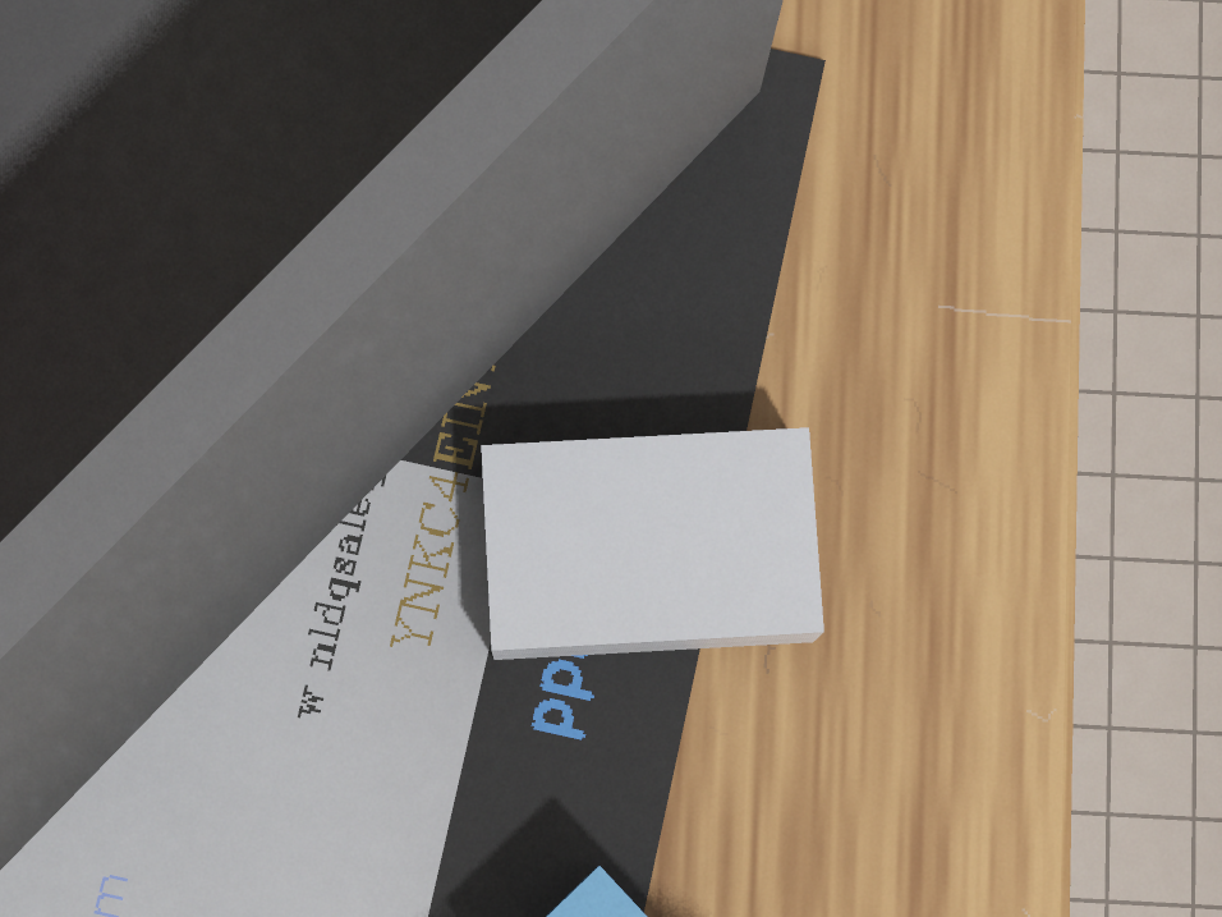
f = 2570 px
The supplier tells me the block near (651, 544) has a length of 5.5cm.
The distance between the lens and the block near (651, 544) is 42.8cm.
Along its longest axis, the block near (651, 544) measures 5.5cm.
